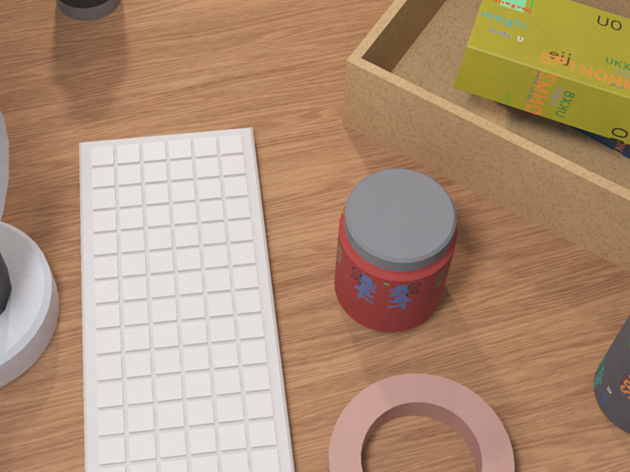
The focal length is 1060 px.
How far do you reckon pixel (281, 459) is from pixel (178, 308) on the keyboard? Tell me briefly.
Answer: About 128 millimetres.
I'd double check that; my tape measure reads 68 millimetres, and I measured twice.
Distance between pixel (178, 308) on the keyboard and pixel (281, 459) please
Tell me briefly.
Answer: It comes to 68 millimetres.
